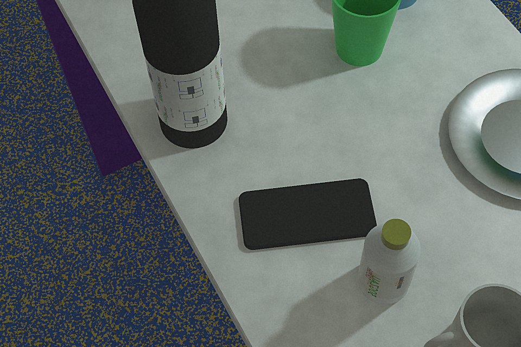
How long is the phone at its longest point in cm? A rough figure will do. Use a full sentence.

The span of the phone along its longest direction is 16 cm.

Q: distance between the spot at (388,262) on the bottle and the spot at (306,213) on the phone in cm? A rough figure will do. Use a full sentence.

The segment joining the spot at (388,262) on the bottle and the spot at (306,213) on the phone has a length of 16 cm.

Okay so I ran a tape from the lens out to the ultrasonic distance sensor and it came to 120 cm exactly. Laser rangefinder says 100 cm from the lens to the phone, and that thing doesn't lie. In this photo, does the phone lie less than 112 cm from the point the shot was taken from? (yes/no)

Yes

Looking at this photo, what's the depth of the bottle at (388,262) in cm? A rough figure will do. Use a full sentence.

In camera coordinates, the bottle at (388,262) has a depth of 87 cm.

